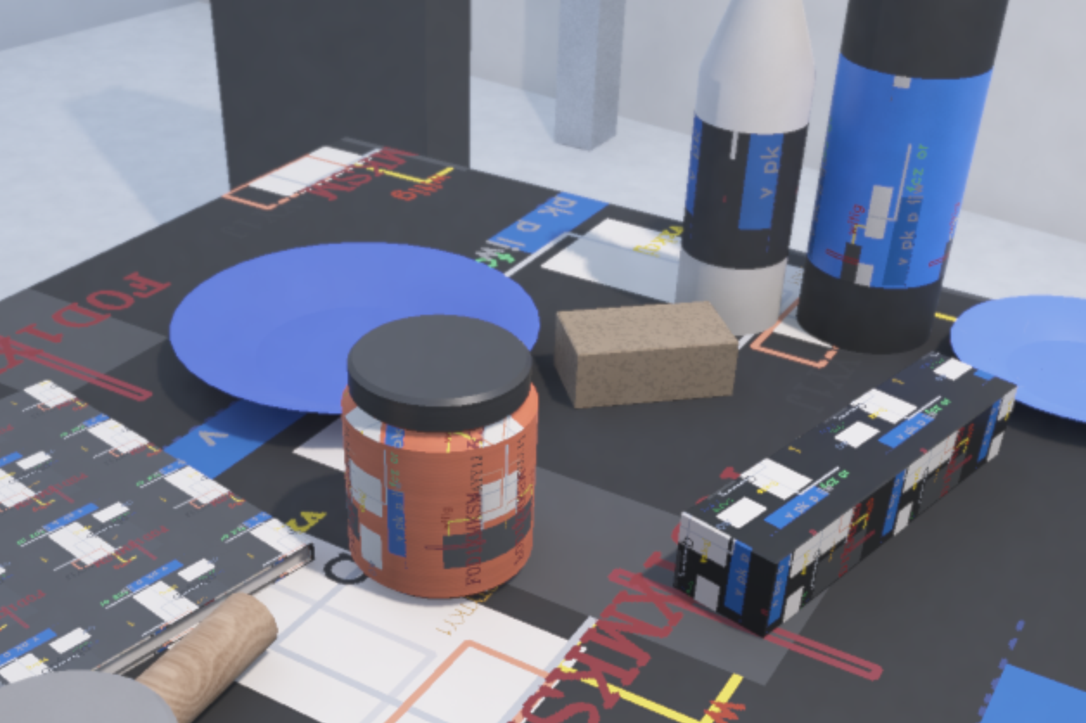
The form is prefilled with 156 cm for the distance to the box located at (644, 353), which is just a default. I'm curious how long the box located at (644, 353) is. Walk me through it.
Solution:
Distance ≈ 67.1 cm
Edges: (554, 361), (736, 347)
Size in the image = √((736 - 554)² + (361 - 347)²) = 183 px
Focal length ≈ 1310 px
Actual size = distance × size in the image / focal length = 67.1 × 183 / 1310 = 9.4 cm
